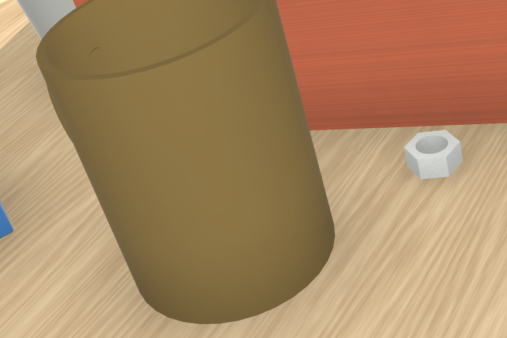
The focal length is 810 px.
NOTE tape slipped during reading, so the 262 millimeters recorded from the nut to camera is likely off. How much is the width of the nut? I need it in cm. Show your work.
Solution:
Depth: about 32.8 cm
Endpoints: (406, 157), (461, 151)
Apparent size = sqrt((461 - 406)^2 + (157 - 151)^2) = 55 px
Physical size = depth * apparent size / focal length = 32.8 * 55 / 810 = 2.2 cm
